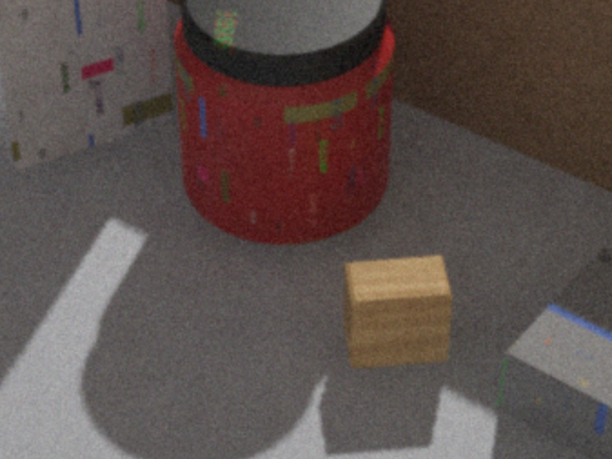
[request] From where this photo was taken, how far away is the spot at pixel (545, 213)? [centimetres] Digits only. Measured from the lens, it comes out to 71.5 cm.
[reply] 71.5
